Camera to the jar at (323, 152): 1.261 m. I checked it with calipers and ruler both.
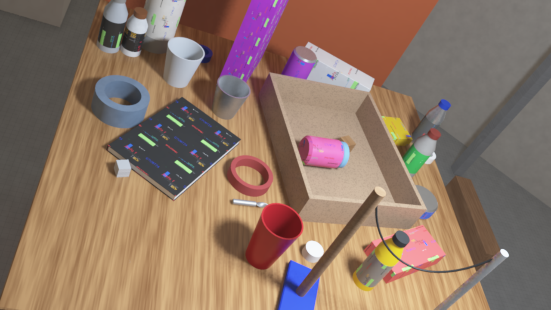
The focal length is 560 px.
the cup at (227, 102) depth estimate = 1.256 m
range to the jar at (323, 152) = 1.261 m
